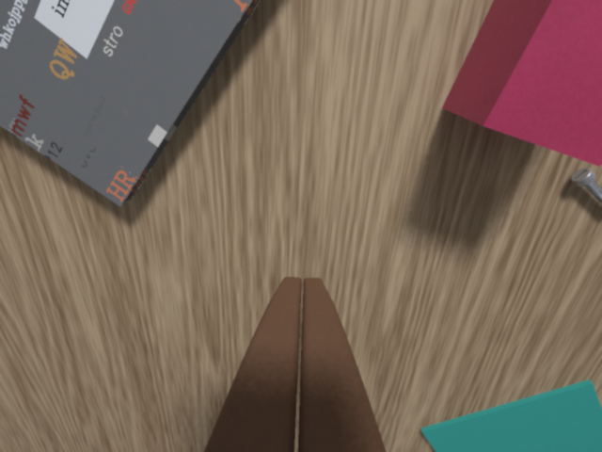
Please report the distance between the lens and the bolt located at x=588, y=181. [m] 0.107 m.
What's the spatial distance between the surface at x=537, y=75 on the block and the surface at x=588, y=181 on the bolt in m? 0.056 m.
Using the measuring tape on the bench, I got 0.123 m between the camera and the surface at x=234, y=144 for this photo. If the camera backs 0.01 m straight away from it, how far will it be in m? 0.133 m.
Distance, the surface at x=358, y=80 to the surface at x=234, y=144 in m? 0.049 m.
